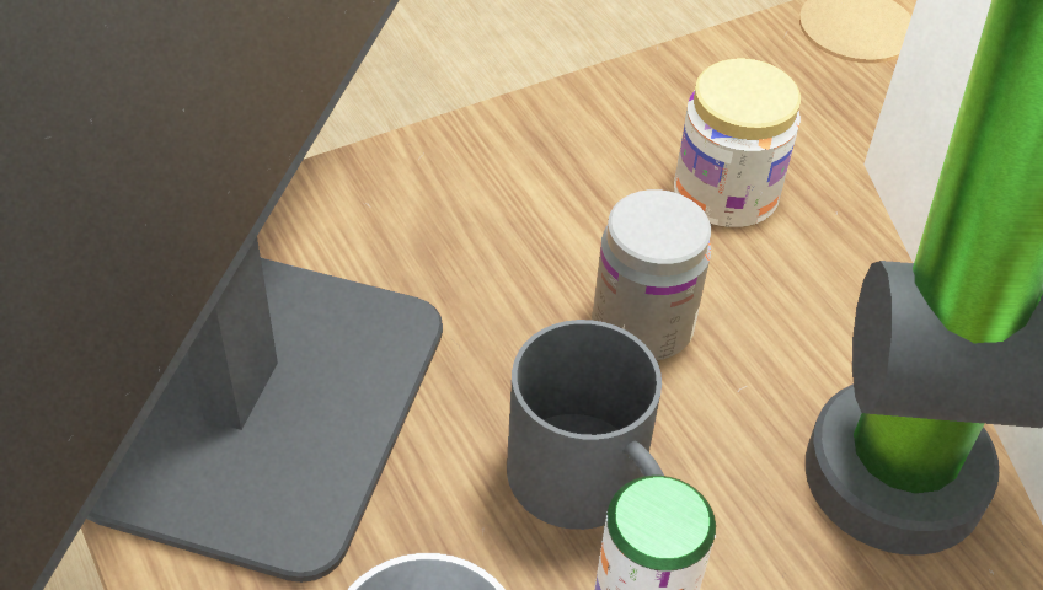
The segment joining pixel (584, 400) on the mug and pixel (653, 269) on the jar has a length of 9 cm.
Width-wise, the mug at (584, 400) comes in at 8 cm.
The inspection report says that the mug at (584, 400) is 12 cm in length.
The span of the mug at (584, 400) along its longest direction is 12 cm.
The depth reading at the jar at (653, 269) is 77 cm.
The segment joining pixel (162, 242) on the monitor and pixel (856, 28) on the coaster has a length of 67 cm.
